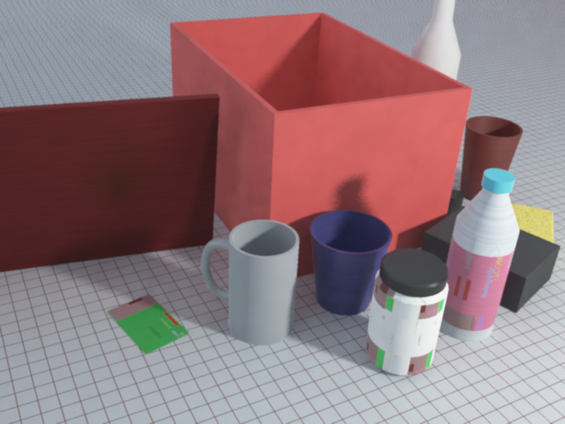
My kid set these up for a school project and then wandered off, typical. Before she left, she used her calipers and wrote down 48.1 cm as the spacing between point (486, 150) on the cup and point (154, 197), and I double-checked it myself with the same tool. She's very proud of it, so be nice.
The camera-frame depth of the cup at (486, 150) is 93.2 cm.
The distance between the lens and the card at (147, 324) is 71 cm.
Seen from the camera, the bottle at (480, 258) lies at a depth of 65.8 cm.
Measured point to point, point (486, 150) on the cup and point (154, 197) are 48.1 cm apart.
